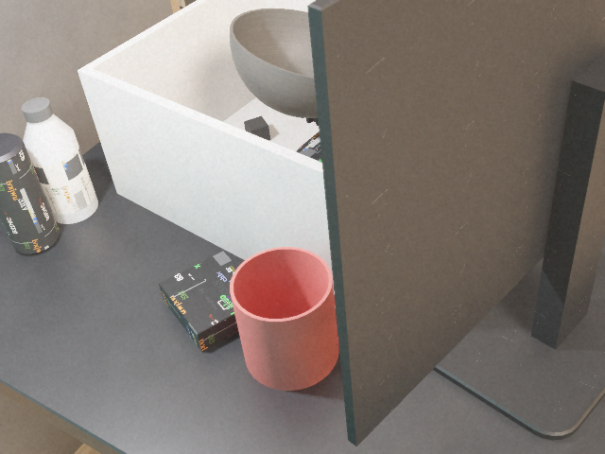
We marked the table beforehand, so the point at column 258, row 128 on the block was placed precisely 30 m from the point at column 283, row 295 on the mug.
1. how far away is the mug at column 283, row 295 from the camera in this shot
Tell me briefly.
74.8 cm.
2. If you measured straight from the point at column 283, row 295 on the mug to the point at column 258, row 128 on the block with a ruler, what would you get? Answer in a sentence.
30 m can't be right. It looks like about 29.6 cm.
